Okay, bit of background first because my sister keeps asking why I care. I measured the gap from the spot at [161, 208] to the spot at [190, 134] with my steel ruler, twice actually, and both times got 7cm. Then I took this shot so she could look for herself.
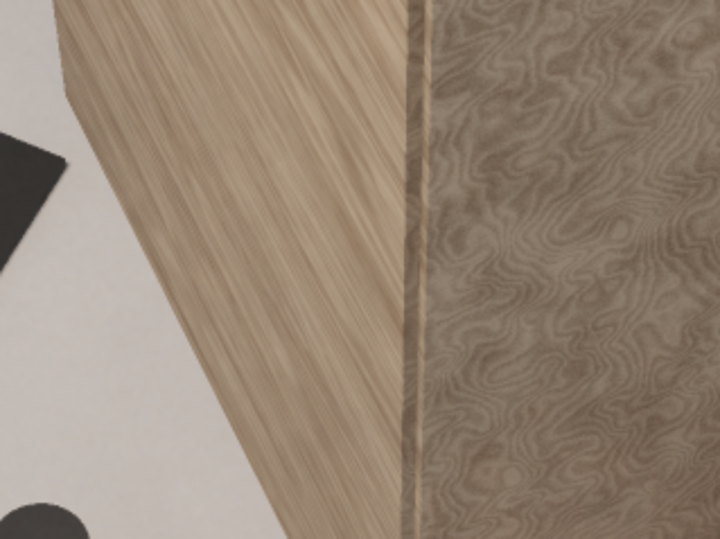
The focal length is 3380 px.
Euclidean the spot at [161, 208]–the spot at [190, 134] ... 7cm
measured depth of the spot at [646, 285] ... 63cm
